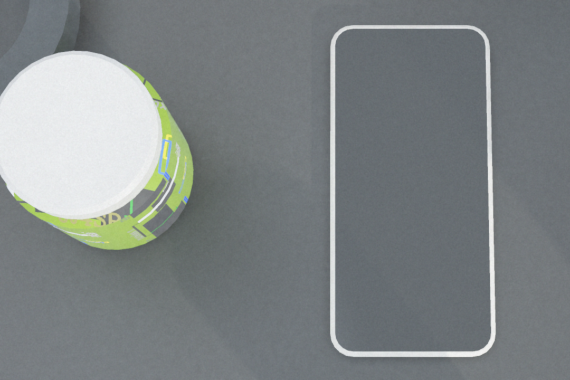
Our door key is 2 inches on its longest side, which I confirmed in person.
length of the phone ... 5.9 inches
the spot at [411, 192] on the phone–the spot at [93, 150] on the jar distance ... 6.1 inches
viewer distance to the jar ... 18.5 inches
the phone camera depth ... 22 inches
